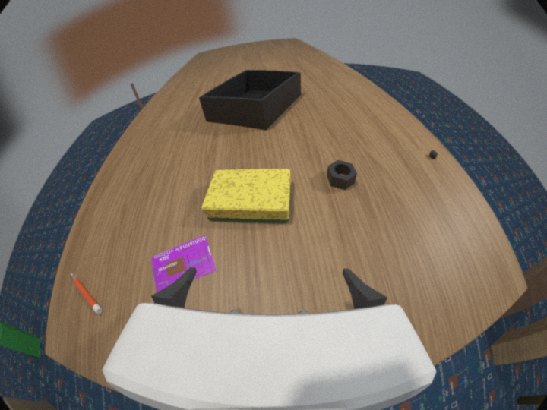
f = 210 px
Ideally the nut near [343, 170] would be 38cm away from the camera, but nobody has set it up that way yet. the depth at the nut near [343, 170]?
The camera is separated from the nut near [343, 170] by 30.1cm.

